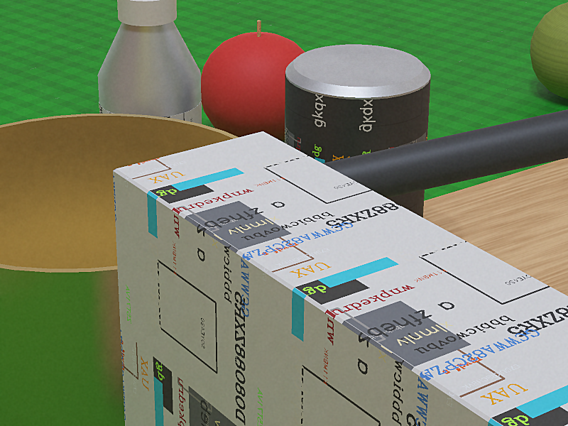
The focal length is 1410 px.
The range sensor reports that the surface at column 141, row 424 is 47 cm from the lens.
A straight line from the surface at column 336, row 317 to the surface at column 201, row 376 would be 8.2 cm long.
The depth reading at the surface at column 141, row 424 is 47 cm.
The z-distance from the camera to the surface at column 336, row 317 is 35.7 cm.
